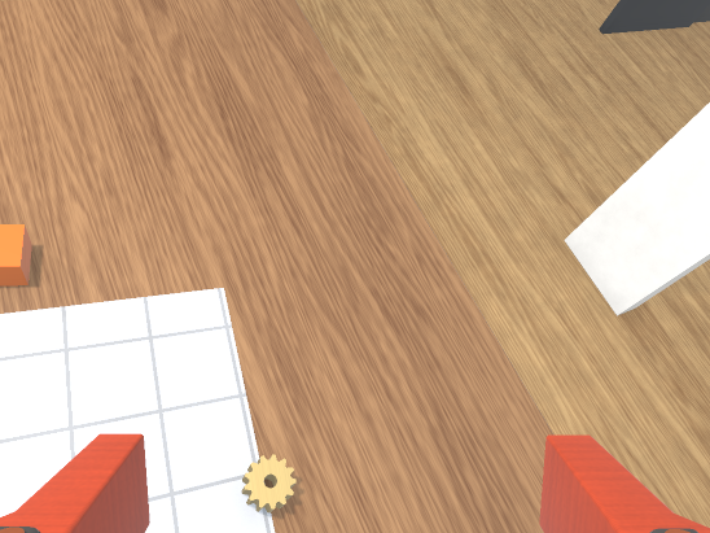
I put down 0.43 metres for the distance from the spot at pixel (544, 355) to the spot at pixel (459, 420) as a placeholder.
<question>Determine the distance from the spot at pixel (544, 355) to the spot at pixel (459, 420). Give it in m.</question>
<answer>Approximately 1.066 m.</answer>
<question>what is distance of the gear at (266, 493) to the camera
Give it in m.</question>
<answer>Approximately 0.285 m.</answer>
